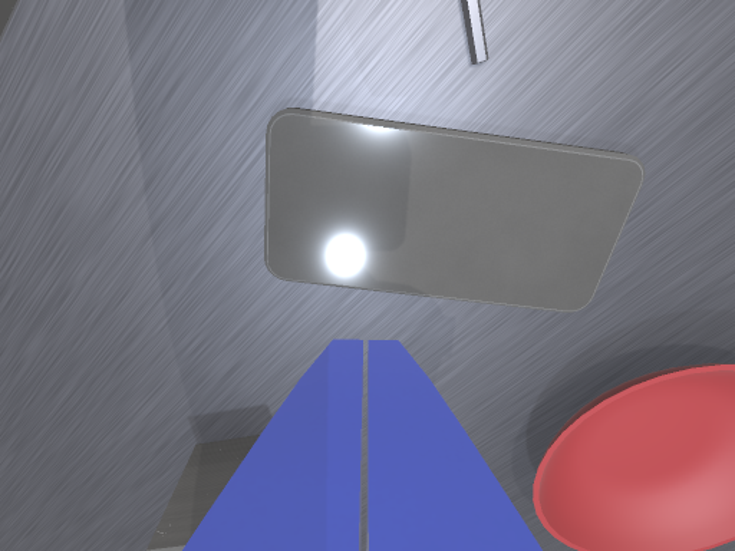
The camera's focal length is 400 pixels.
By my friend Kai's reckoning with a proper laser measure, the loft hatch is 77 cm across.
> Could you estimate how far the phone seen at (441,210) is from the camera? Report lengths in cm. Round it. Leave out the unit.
16
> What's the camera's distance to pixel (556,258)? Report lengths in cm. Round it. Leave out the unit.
16
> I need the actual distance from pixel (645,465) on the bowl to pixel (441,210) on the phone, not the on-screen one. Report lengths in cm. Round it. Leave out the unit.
19
